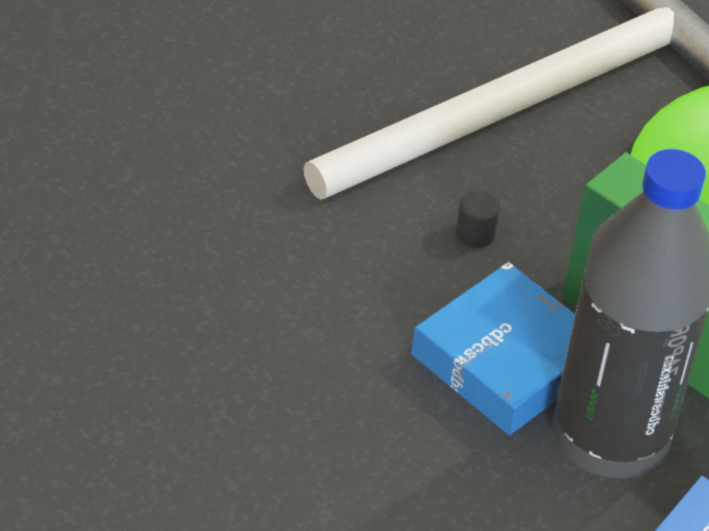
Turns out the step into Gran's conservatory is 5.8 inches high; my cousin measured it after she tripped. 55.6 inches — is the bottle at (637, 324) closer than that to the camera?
yes
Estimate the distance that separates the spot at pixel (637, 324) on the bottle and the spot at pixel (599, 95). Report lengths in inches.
13.2 inches
